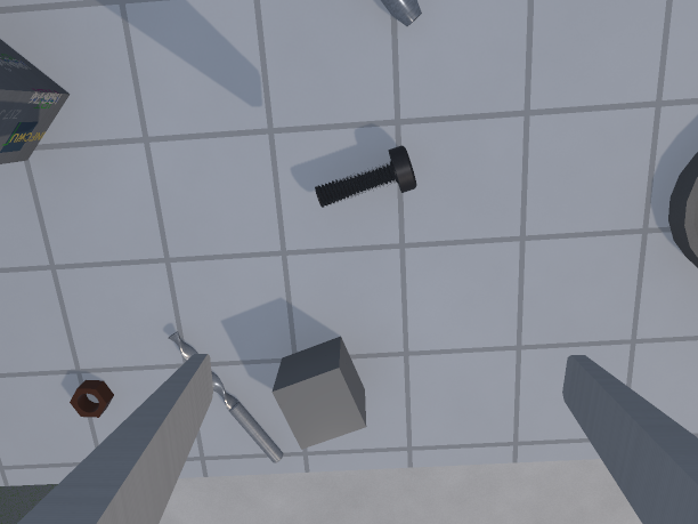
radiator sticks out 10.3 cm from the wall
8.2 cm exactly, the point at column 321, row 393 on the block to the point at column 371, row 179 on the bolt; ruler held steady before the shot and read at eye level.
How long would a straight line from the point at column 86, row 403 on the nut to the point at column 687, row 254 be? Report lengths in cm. around 25.8 cm
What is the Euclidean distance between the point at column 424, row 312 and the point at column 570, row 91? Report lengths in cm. around 10 cm
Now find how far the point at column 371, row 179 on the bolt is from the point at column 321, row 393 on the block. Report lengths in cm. 8.2 cm
